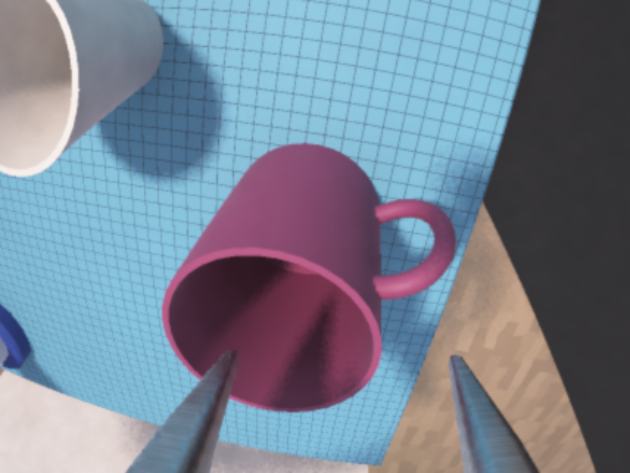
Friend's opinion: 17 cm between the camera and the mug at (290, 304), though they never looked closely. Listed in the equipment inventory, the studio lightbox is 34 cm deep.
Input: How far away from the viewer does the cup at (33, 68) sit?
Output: 18.7 cm
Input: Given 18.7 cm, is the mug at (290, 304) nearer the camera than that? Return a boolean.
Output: false
